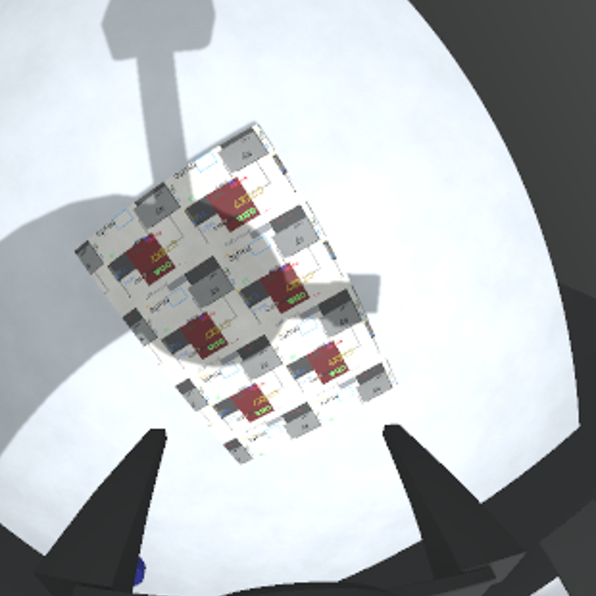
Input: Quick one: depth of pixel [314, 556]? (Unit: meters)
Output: about 0.366 meters
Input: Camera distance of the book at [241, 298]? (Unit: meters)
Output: about 0.253 meters
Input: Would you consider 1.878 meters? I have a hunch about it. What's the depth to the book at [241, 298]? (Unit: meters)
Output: about 0.253 meters
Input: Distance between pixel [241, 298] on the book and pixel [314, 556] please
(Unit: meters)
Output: about 0.345 meters
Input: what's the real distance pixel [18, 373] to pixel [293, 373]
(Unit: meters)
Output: about 0.254 meters
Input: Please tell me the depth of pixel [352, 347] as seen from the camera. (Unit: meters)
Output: about 0.274 meters
